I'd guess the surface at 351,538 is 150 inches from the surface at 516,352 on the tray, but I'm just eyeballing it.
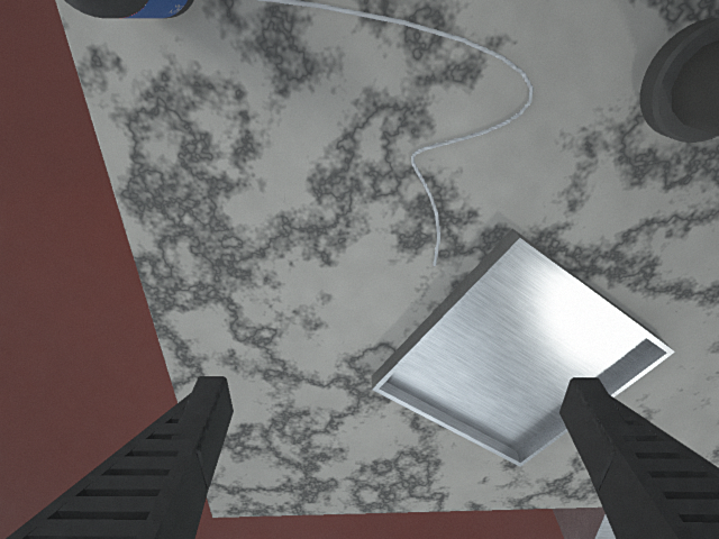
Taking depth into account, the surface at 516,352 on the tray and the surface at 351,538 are 70.4 inches apart.
